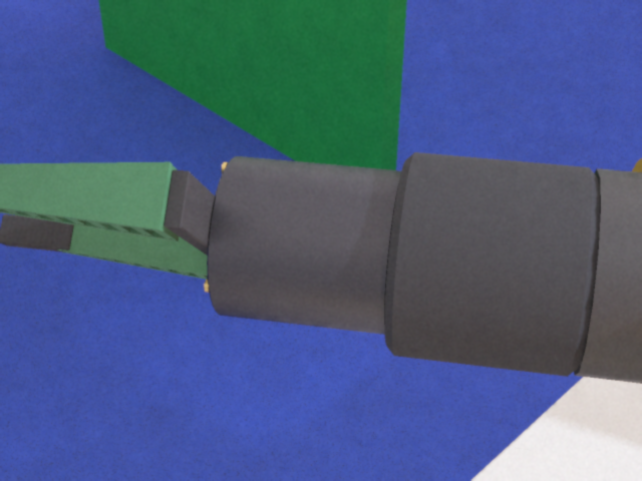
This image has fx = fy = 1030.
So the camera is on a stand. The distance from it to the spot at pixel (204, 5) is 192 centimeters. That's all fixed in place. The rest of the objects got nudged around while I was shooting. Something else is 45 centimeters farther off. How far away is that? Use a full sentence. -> It works out to 237 centimeters.
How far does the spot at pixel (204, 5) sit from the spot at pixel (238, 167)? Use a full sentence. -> Going straight from the spot at pixel (238, 167) to the spot at pixel (204, 5) covers 162 centimeters.
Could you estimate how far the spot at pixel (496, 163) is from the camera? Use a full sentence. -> The range from the camera to the spot at pixel (496, 163) is 35 centimeters.
